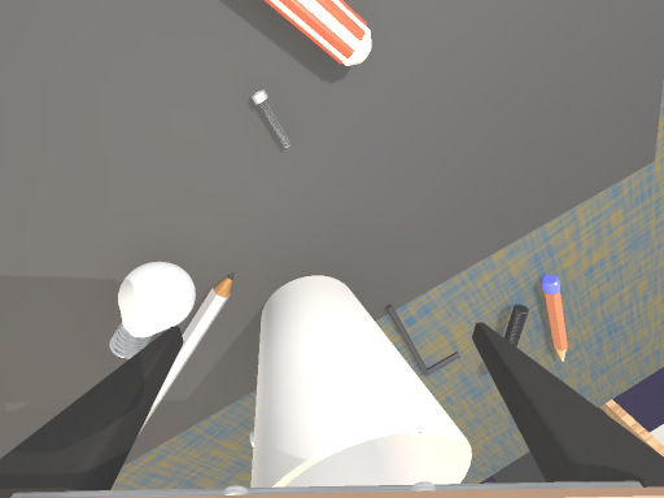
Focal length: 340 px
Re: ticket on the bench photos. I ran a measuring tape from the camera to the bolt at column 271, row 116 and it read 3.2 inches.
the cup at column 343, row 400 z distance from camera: 2.5 inches
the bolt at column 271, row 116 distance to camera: 3.2 inches
